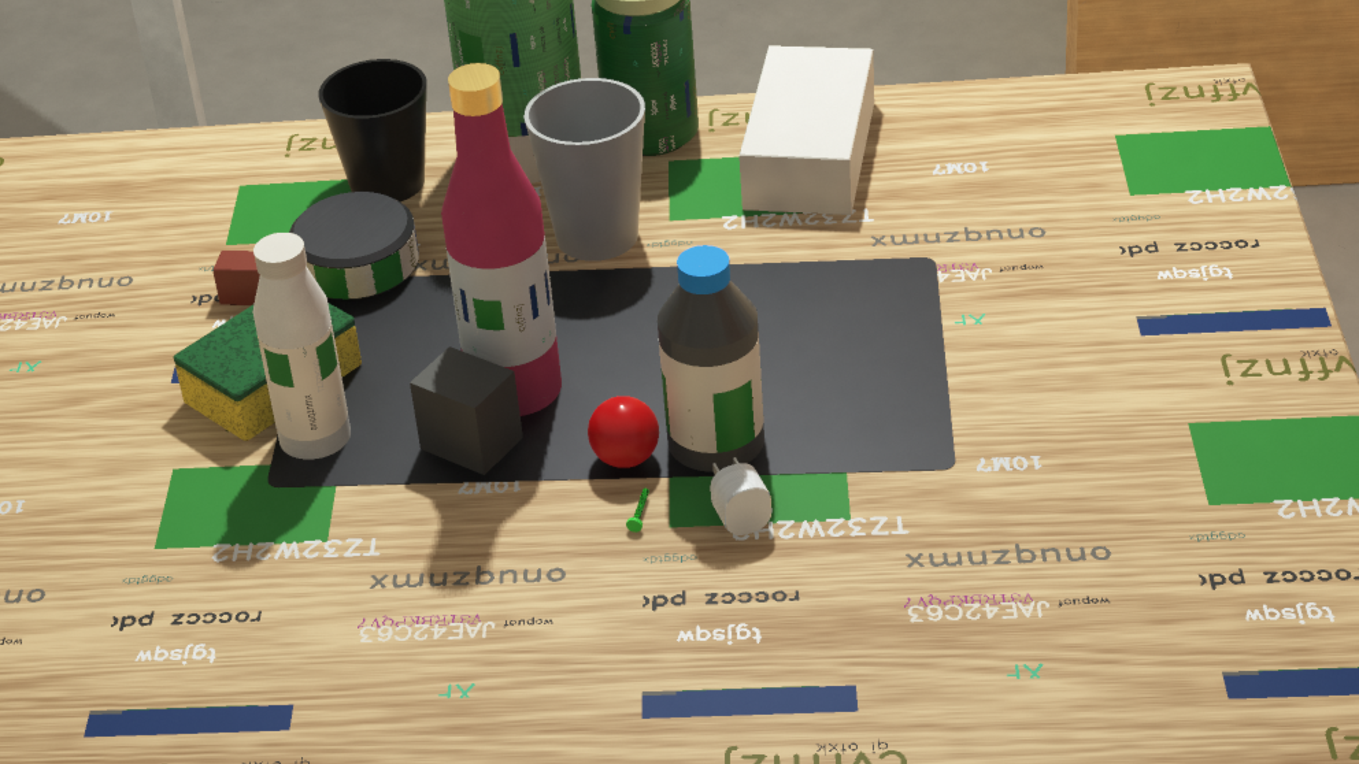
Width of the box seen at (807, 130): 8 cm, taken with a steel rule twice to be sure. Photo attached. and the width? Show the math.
Real size ≈ 8.0 cm, as given
So the width is 8.0 cm.
